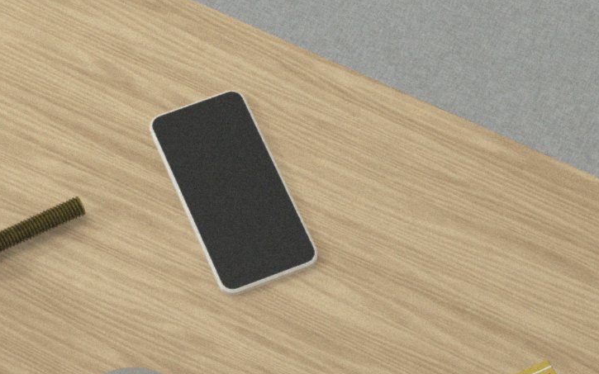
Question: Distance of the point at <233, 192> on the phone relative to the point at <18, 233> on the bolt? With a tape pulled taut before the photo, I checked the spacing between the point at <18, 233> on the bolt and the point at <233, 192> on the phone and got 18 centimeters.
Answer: It comes to 18 centimeters.

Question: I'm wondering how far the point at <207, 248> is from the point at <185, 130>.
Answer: Straight line: 11 centimeters.

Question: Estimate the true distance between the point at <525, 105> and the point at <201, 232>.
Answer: It comes to 135 centimeters.

